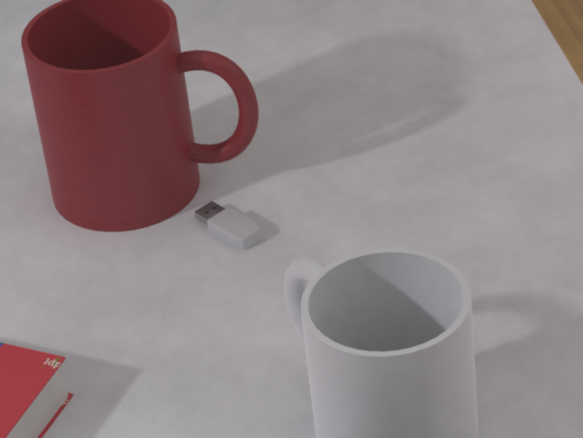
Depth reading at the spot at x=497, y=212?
100.4 cm.
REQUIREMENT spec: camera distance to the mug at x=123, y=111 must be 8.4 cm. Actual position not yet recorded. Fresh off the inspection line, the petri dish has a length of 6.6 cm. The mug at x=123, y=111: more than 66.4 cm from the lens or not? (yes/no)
Yes.
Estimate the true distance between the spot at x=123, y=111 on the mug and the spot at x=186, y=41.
18.8 cm.
